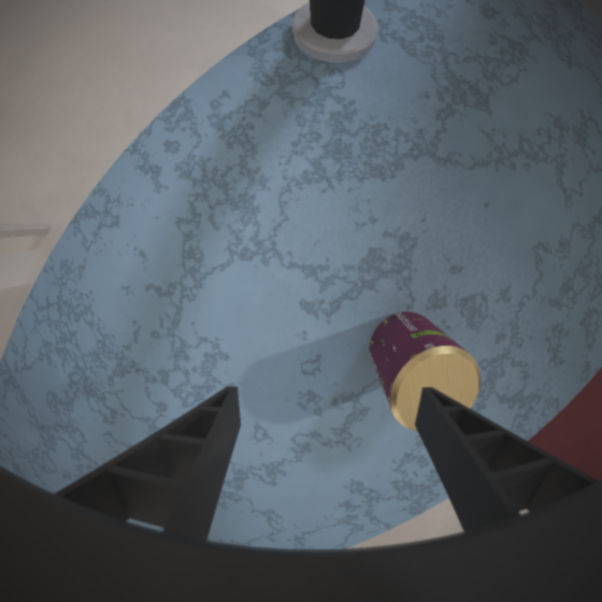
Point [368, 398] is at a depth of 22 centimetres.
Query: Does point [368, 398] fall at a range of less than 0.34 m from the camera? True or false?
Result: True.
